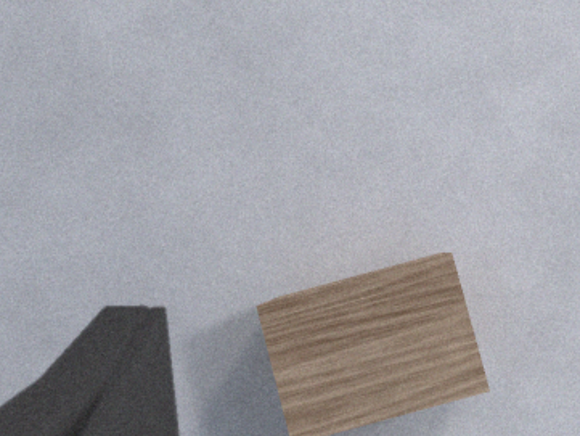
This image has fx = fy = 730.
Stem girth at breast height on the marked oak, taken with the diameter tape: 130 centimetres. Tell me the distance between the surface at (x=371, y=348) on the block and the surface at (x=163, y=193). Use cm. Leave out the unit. 10.3
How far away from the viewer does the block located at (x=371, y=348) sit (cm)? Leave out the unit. 22.3
